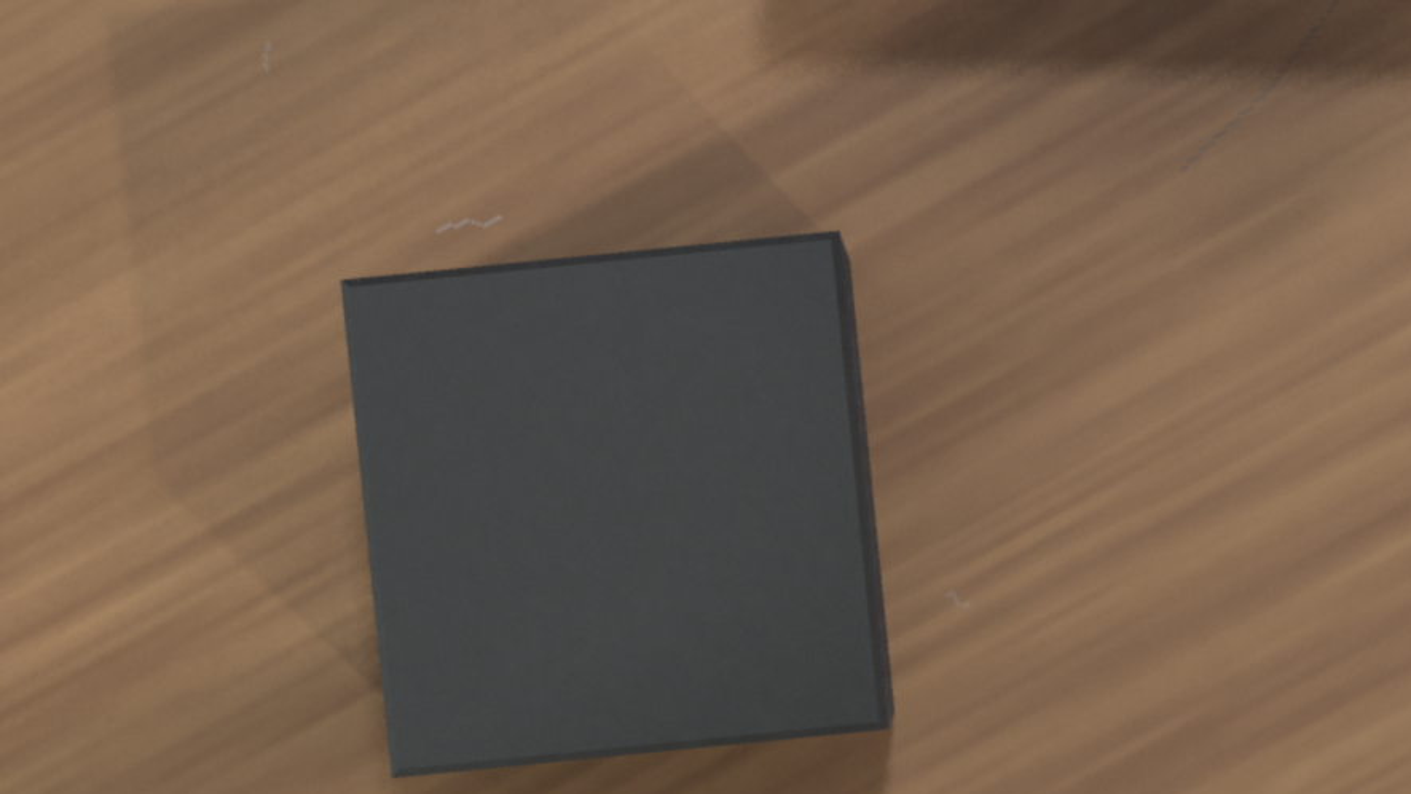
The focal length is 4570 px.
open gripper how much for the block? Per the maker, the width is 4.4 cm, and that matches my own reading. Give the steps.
Physical span = 4.4 cm, as given
There's nothing to calculate: the width is 4.4 cm.
